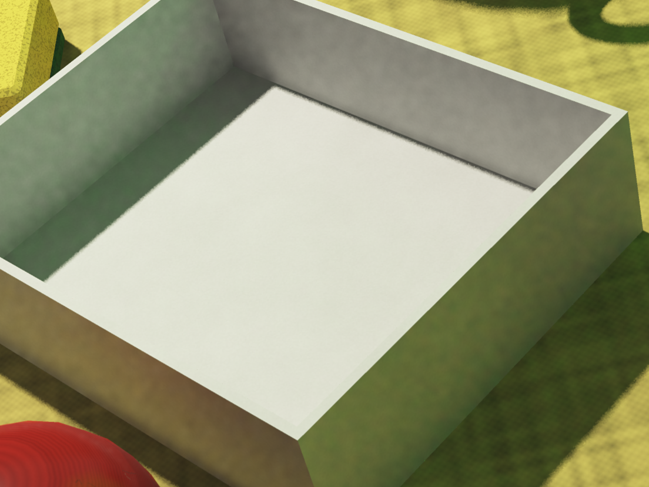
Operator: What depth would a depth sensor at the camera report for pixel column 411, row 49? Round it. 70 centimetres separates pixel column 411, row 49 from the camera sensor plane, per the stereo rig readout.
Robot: Based on your figure, 70 centimetres.
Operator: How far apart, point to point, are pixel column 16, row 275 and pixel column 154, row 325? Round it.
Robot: 7 centimetres
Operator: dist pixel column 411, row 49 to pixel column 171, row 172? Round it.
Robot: Straight line: 13 centimetres.
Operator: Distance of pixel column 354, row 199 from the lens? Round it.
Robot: 72 centimetres from the camera.
